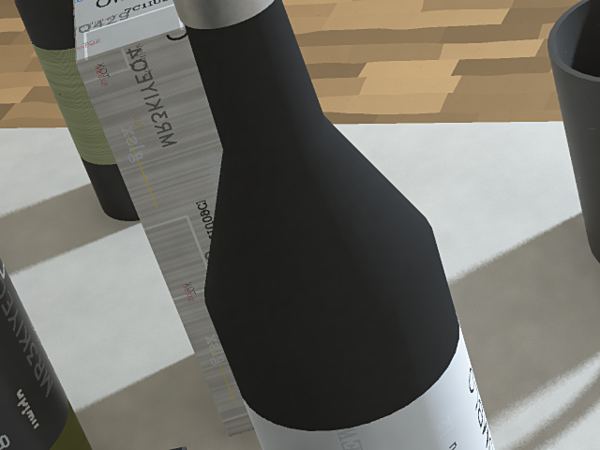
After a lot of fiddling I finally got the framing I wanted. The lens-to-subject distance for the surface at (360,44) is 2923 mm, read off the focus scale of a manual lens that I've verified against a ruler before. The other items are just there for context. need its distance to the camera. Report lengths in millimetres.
2923 mm

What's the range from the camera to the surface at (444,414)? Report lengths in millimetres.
651 mm

